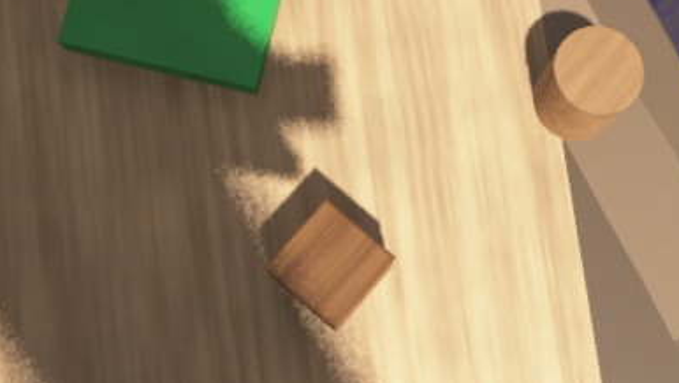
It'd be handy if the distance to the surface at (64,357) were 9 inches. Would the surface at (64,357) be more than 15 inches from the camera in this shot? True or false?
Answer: False.
